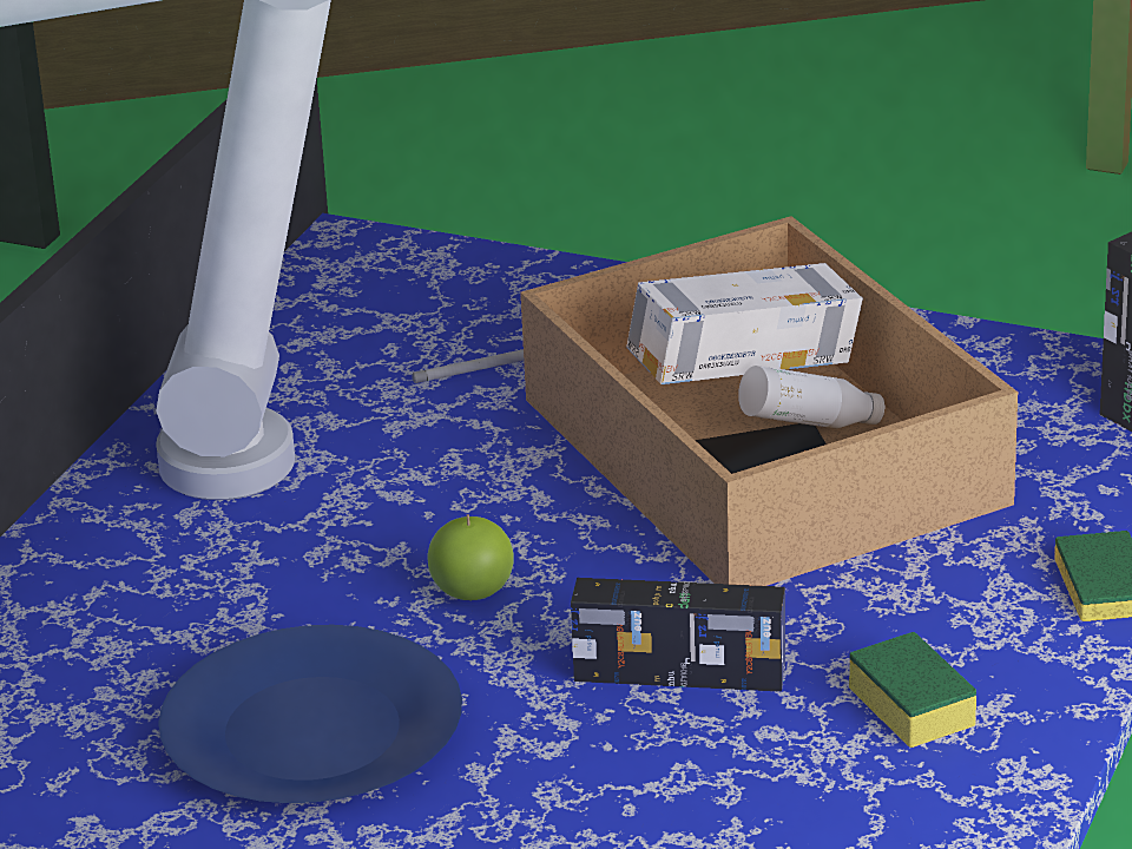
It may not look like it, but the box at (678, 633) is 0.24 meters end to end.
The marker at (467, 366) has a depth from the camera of 4.49 meters.
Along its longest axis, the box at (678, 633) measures 0.24 meters.
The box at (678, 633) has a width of 0.12 meters.
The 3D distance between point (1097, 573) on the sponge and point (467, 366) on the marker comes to 0.94 meters.
